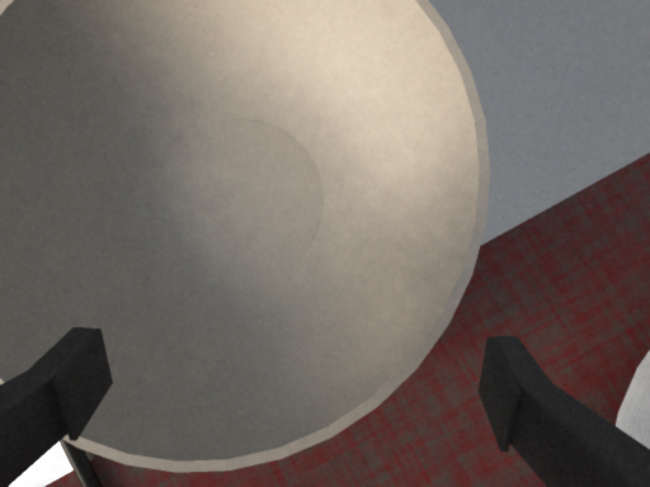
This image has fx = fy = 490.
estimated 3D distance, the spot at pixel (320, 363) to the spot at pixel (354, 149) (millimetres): 81
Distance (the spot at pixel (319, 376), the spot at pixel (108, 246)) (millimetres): 97
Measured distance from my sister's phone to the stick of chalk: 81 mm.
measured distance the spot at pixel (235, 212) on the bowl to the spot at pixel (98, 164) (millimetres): 57
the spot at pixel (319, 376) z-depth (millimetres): 160
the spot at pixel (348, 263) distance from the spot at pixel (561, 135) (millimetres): 97
